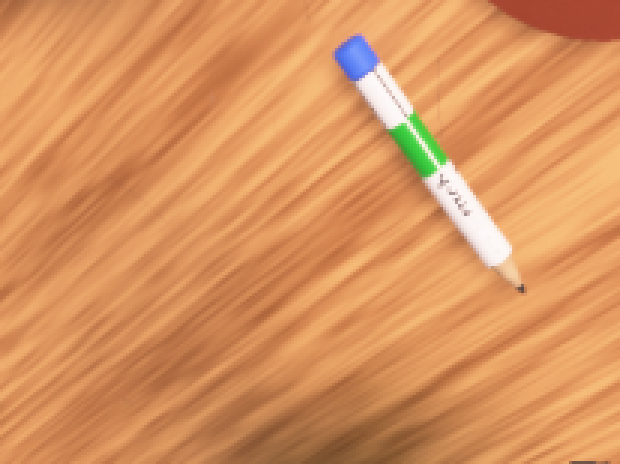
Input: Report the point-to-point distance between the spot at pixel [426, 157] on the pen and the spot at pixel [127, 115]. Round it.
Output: 10 centimeters
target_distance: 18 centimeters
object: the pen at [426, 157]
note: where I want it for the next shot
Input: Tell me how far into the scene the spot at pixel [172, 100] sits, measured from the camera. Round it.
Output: 29 centimeters
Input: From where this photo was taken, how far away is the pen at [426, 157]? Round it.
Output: 27 centimeters
